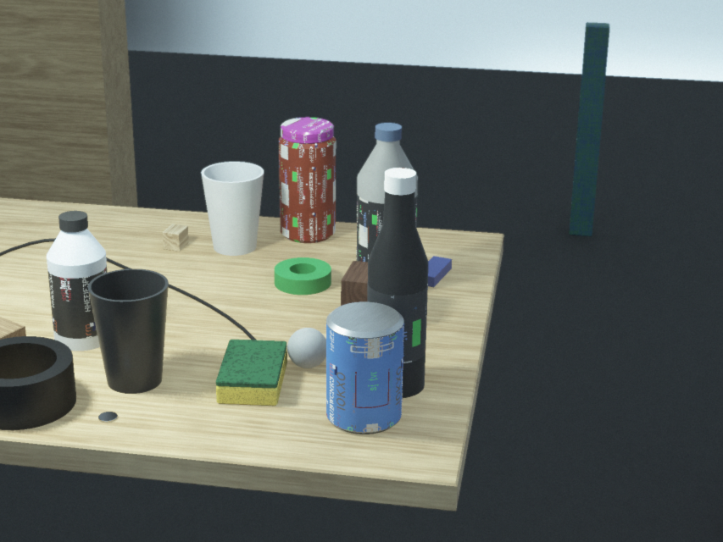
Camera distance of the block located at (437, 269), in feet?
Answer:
5.3
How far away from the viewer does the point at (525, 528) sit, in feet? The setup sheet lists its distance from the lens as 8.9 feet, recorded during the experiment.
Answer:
8.9
